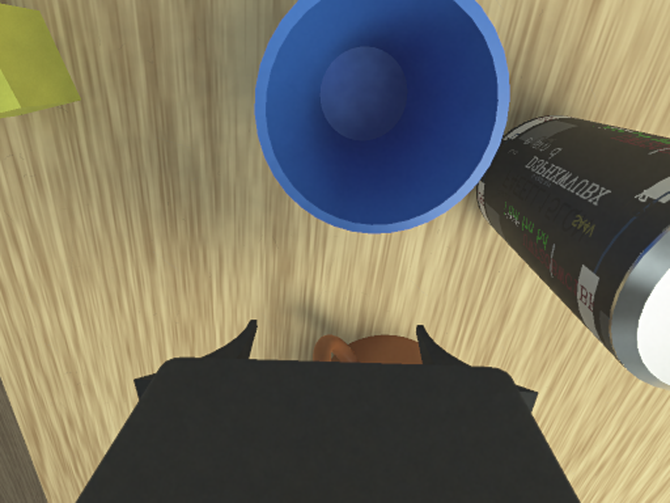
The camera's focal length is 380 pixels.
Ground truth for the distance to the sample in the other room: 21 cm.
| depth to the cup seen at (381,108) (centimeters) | 18.6 |
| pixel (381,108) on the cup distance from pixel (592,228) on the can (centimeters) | 11.1 |
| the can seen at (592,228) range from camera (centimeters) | 11.1 |
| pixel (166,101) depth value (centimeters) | 19 |
